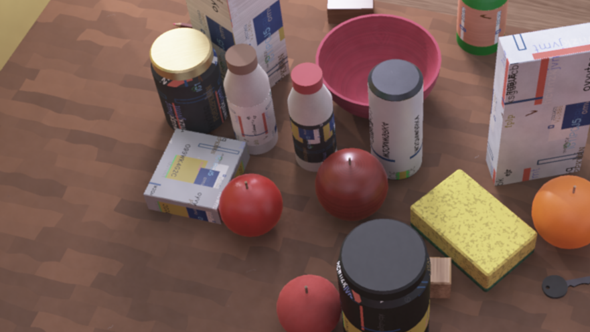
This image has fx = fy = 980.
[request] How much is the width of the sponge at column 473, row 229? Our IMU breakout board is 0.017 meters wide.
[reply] approx. 0.076 meters
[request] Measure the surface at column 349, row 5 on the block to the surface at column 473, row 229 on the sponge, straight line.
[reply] approx. 0.342 meters
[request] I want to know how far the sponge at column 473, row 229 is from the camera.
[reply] approx. 0.946 meters
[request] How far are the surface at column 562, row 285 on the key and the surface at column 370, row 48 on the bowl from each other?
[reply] approx. 0.353 meters
